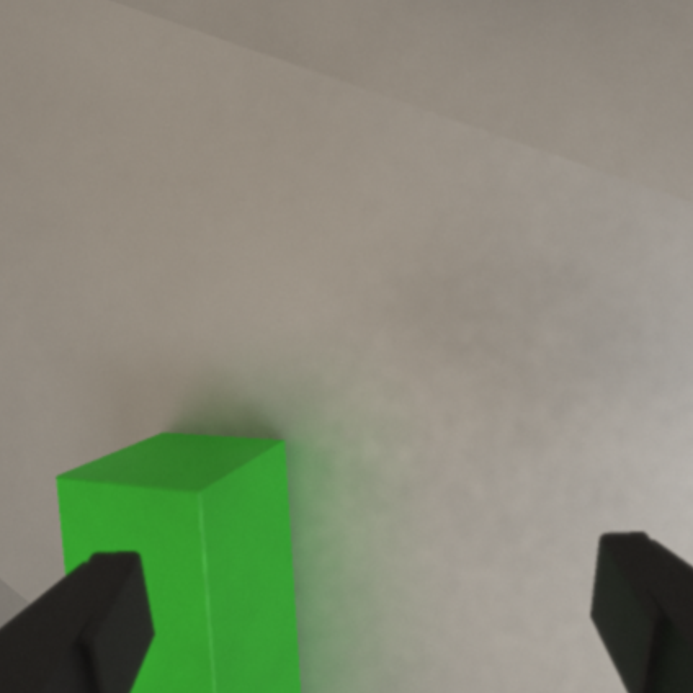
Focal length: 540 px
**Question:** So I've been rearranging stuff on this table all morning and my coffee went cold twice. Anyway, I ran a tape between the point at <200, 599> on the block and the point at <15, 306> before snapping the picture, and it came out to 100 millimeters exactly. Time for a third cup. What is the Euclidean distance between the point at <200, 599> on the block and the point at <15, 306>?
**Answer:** 100 millimeters

